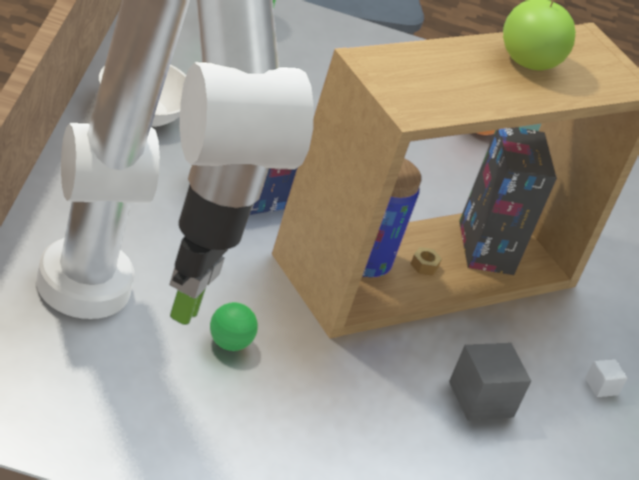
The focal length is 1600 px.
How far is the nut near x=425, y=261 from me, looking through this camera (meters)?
1.99
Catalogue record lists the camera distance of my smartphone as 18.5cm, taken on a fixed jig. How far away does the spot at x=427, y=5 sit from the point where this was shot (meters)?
3.99
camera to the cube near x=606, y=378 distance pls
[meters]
1.91
